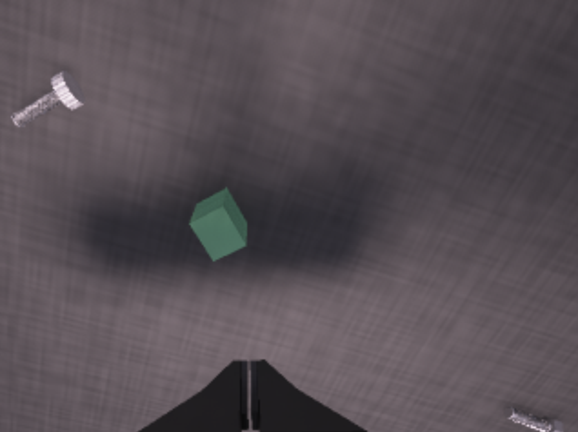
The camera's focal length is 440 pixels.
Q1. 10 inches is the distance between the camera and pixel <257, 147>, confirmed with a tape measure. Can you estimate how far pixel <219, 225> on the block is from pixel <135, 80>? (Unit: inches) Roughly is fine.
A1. 3 inches

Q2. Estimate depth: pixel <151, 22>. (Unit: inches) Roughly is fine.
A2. 9 inches

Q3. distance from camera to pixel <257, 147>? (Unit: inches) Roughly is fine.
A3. 10 inches

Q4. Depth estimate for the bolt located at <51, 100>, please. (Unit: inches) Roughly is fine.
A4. 9 inches

